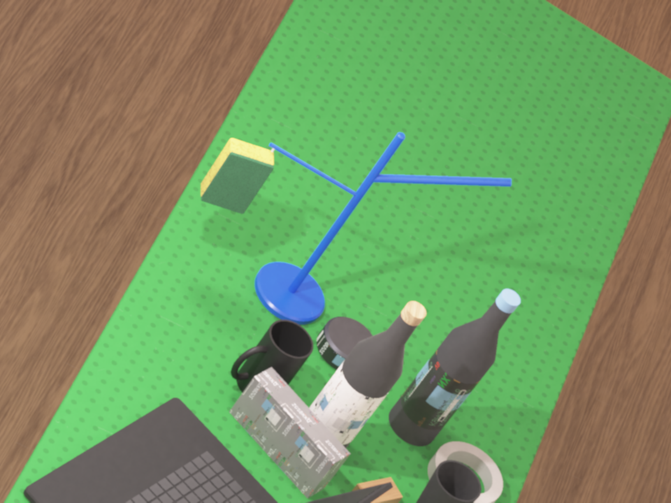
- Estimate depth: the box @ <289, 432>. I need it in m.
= 4.86
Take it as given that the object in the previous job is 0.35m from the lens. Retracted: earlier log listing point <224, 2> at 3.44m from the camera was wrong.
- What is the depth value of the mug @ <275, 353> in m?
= 4.89
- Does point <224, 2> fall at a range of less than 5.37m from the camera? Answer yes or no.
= No
